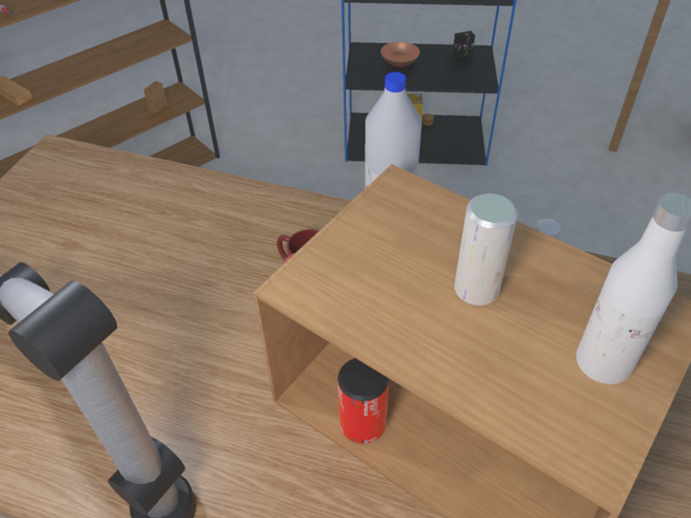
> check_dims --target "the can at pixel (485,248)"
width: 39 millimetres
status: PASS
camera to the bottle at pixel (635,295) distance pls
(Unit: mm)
477 millimetres.
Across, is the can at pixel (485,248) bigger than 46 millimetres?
No.
